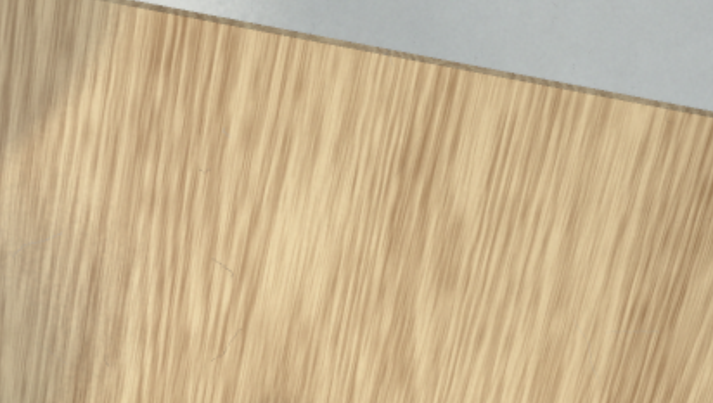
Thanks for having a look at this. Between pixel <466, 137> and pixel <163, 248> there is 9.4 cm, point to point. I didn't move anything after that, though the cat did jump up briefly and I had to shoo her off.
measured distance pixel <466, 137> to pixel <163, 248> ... 9.4 cm
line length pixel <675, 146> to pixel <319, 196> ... 10.5 cm
